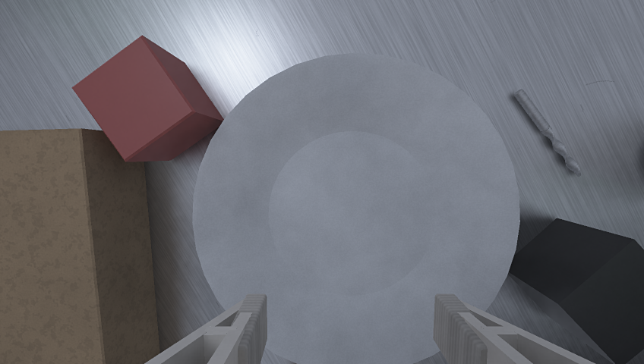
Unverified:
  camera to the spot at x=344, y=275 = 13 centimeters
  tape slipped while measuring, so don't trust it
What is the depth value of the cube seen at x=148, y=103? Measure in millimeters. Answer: 136mm.
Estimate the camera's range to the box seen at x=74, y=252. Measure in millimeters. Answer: 140mm.
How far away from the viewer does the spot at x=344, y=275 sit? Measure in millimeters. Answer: 182mm.
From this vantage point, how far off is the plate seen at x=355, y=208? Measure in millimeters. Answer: 178mm.
